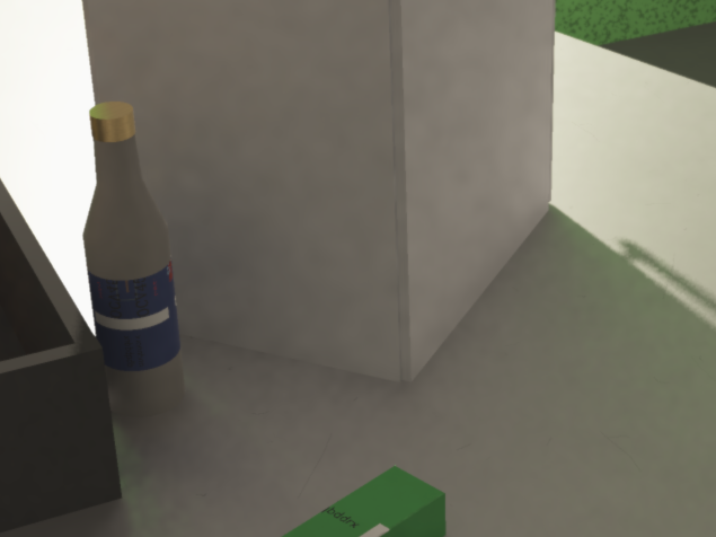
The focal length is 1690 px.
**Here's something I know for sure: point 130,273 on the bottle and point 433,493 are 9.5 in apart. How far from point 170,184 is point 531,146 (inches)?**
11.6 in.

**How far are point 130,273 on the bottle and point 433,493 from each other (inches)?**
9.5 in.

